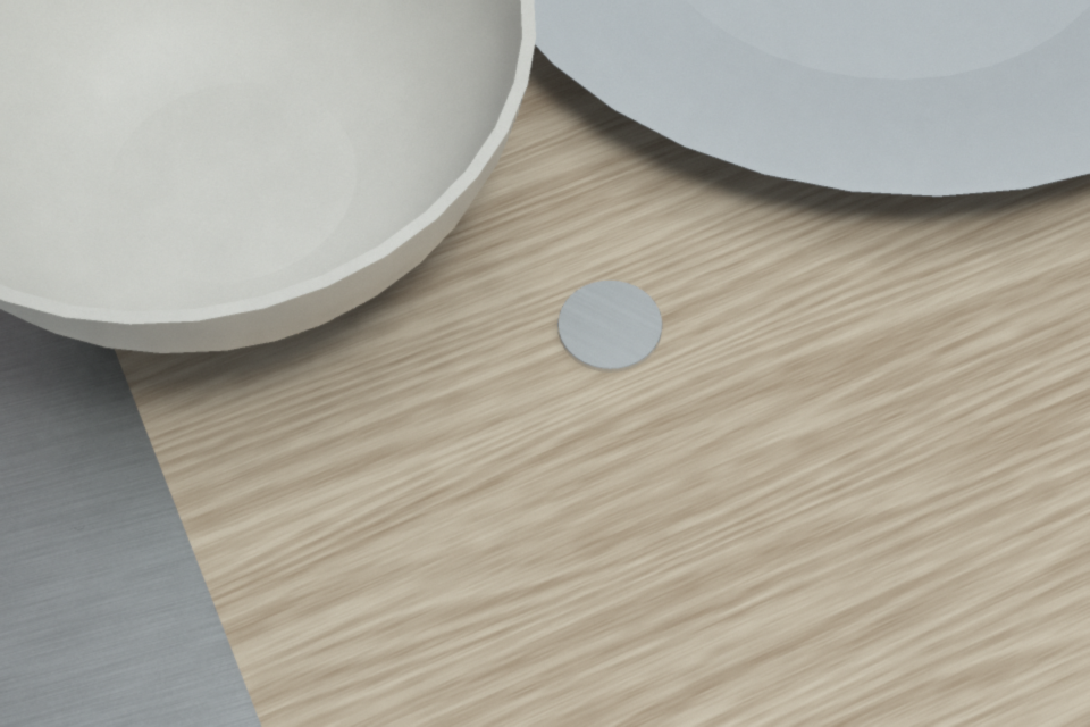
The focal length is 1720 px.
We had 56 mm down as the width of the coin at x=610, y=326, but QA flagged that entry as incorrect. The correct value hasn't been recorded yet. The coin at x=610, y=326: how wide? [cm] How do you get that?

Distance ≈ 41.3 cm
Edges: (558, 326), (661, 326)
Span in pixels = 661 - 558 = 103 px
True span = distance · span in pixels / focal length = 41.3 · 103 / 1720 = 2.5 cm
